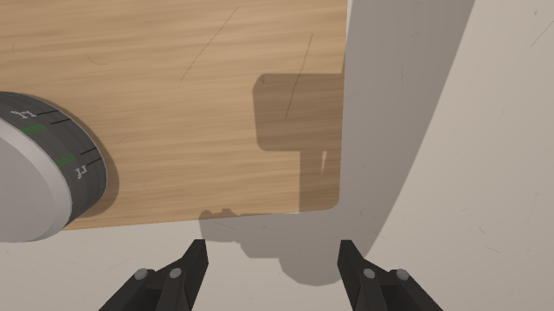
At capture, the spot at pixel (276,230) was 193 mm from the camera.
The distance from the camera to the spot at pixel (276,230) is 193 mm.
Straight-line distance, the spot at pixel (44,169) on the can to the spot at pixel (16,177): 17 mm.
